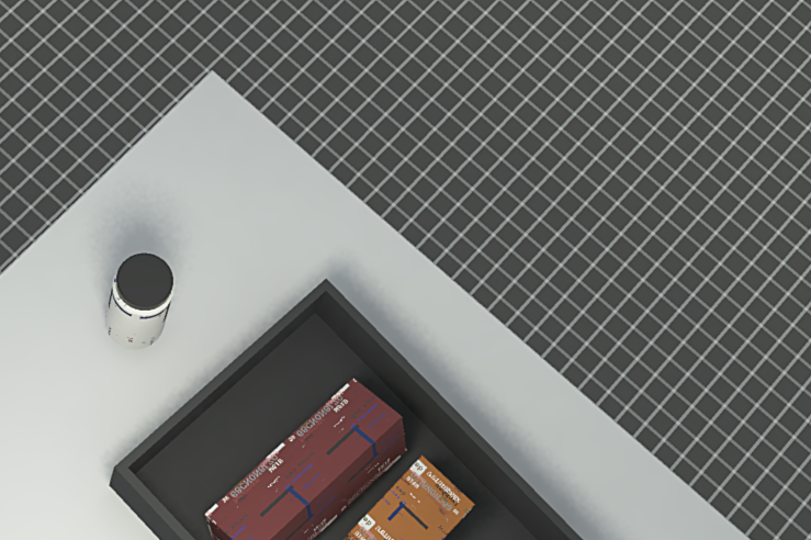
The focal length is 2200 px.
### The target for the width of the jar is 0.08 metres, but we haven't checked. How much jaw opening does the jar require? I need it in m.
0.06 metres

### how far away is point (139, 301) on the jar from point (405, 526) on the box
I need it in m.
0.35 metres

